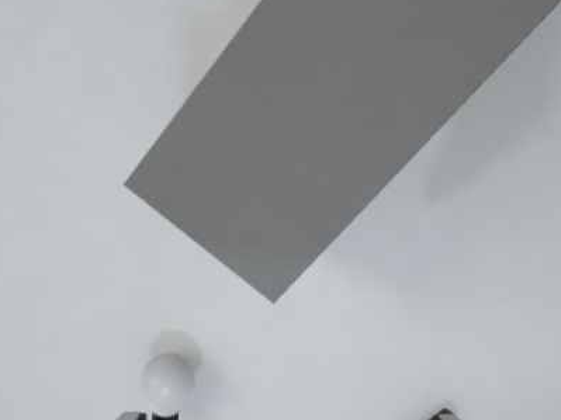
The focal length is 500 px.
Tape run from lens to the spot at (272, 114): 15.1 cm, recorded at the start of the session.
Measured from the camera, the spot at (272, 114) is 15.1 cm away.
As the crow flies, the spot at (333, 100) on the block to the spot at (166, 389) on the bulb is 16.2 cm.
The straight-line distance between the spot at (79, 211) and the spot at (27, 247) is 3.5 cm.
